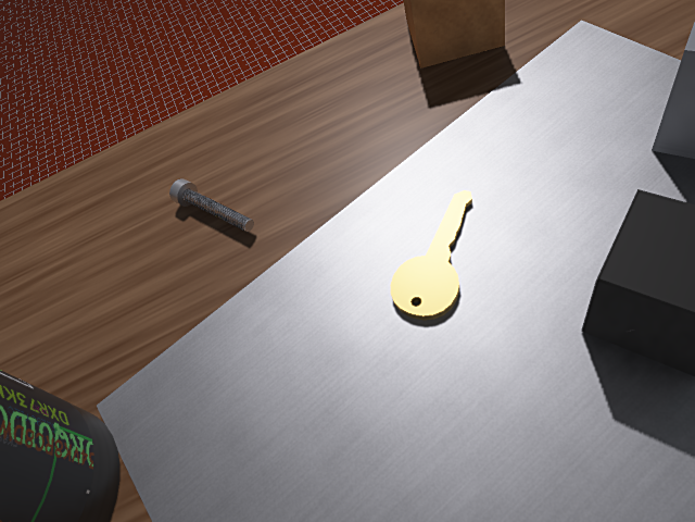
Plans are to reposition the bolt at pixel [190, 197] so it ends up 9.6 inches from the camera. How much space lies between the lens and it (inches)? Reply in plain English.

Depth: 9.5 inches.

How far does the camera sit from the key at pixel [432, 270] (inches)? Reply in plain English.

Looks like 7.8 inches.

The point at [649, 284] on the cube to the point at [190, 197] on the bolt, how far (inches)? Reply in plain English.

The distance is about 7.2 inches.

